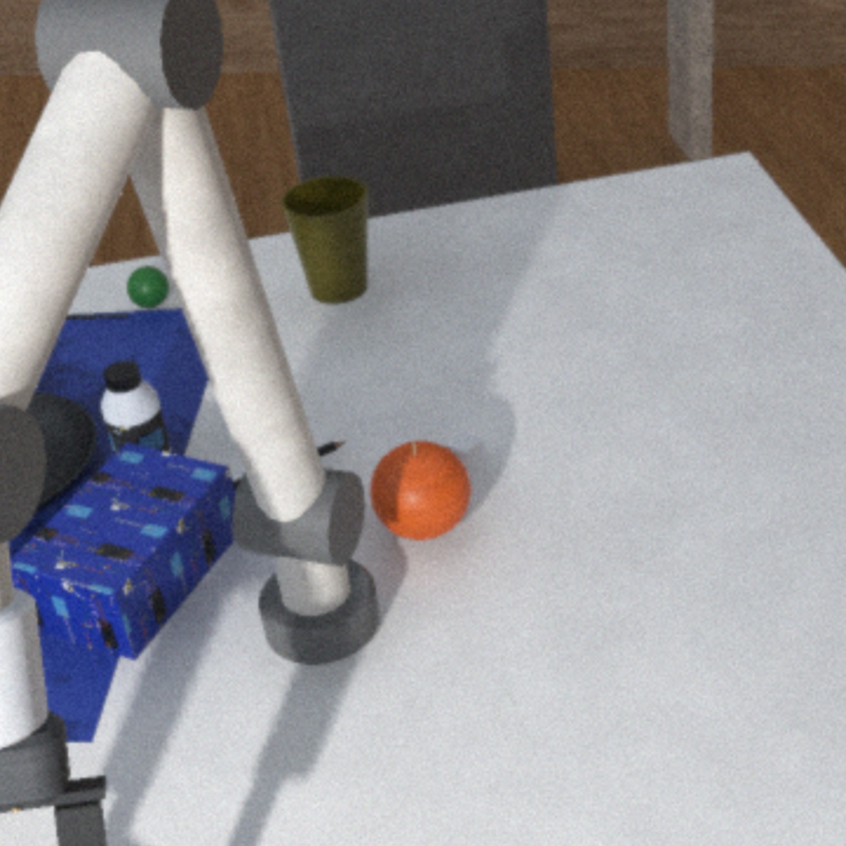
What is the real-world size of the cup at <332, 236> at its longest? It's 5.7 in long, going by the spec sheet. 5.7 in
